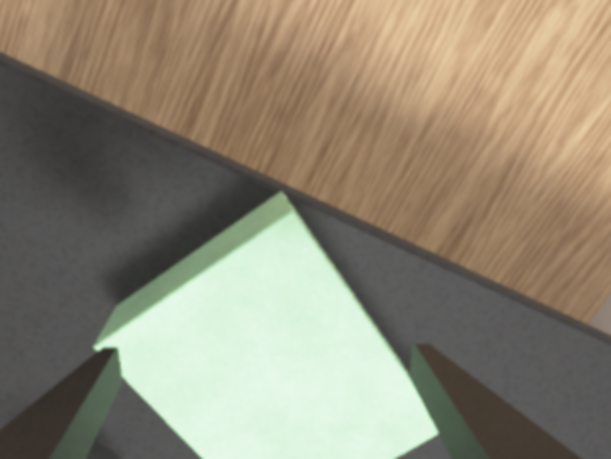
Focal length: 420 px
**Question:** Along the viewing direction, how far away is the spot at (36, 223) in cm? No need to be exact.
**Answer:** 19

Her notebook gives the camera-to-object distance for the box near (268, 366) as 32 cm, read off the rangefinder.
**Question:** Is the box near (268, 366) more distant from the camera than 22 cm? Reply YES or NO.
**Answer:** YES

